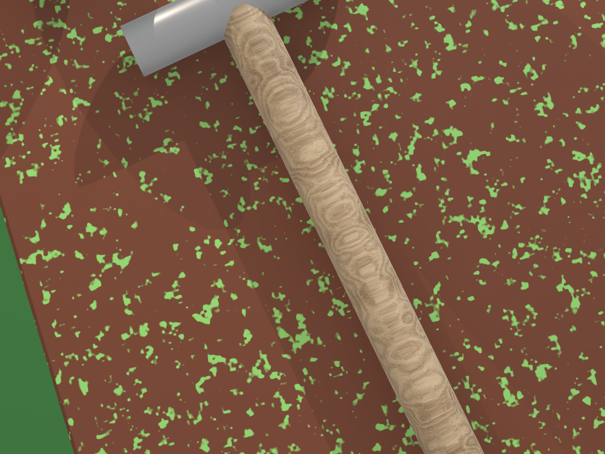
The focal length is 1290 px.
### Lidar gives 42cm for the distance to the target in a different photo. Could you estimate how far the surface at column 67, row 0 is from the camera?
64cm

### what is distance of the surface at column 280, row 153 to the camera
61cm

